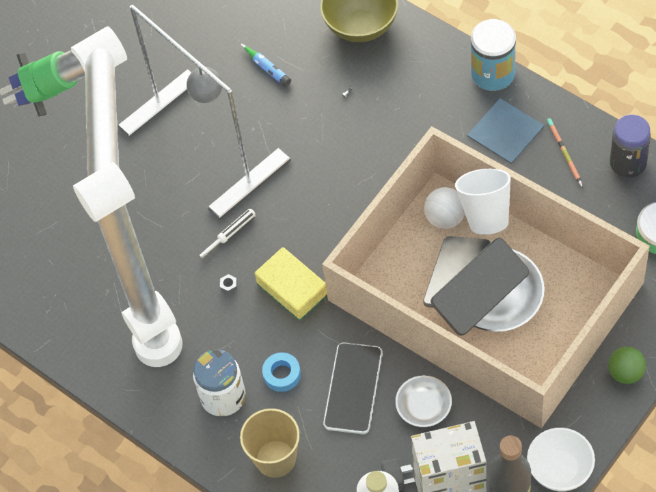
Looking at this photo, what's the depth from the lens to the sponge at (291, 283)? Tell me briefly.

Looks like 2.89 m.

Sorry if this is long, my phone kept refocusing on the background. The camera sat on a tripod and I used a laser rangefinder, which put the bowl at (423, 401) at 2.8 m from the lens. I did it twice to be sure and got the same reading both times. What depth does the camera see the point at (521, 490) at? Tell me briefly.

It's 2.59 m away.

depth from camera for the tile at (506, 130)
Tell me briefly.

Depth: 3.03 m.

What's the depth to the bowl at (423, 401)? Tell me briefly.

It's 2.8 m away.

